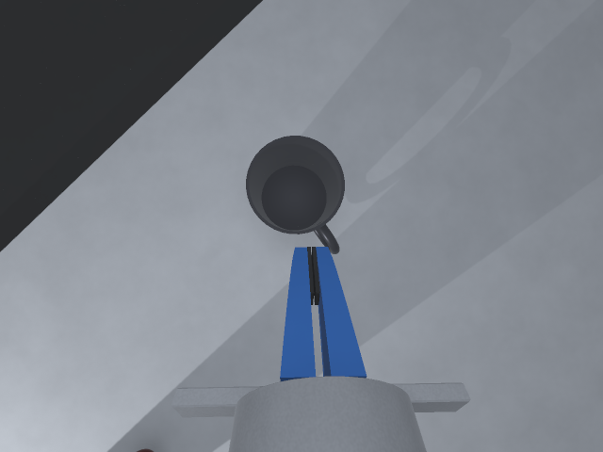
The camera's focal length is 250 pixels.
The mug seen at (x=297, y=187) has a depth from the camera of 0.323 meters.
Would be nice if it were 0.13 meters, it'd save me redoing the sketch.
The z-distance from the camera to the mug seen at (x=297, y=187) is 0.323 meters.
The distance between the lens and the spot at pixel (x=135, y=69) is 0.933 meters.
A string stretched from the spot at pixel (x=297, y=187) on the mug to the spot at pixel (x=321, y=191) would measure 0.033 meters.
